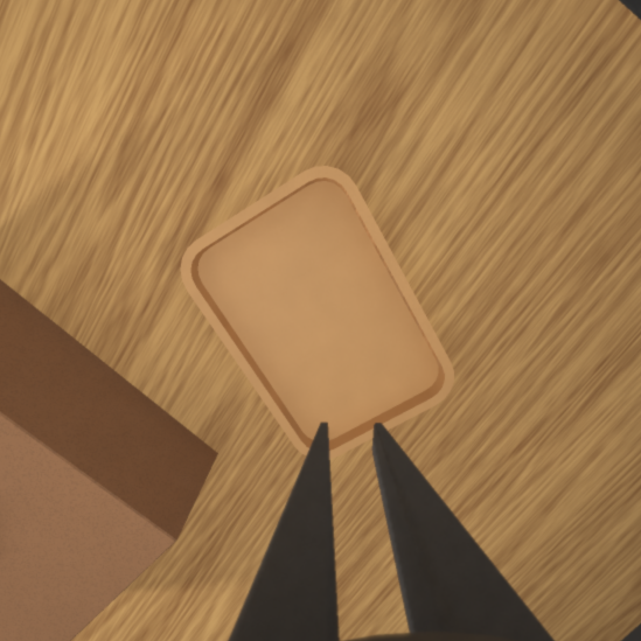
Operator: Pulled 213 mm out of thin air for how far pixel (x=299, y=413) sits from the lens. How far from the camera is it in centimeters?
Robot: 26.7
